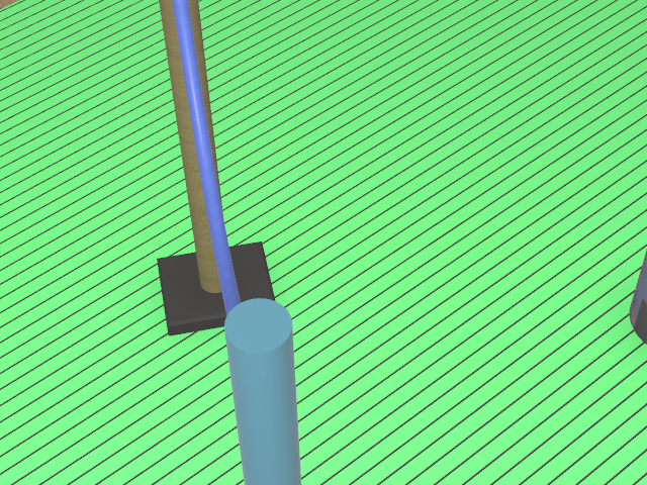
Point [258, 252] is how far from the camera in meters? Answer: 0.892 m
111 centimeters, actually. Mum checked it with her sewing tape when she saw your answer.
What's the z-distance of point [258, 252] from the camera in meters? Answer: 1.11 m
